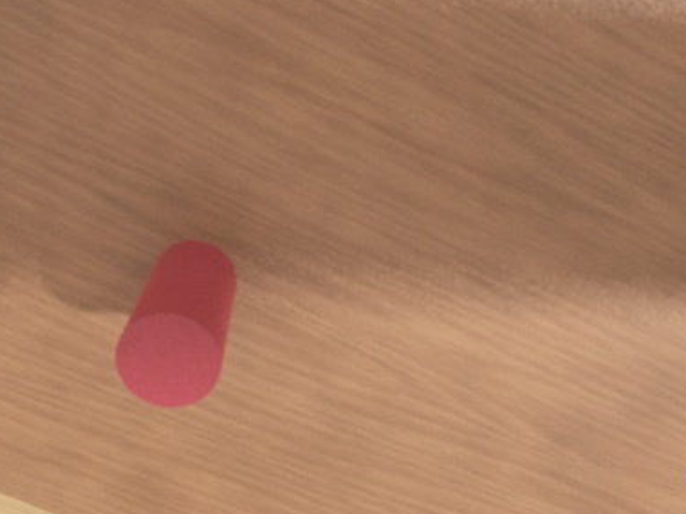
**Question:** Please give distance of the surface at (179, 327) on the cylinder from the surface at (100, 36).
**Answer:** Approximately 8 cm.

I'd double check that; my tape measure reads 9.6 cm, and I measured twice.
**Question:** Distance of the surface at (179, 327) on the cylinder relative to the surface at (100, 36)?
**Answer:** Using the given value, 9.6 cm.

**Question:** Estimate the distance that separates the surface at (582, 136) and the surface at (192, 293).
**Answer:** Straight line: 13.2 cm.

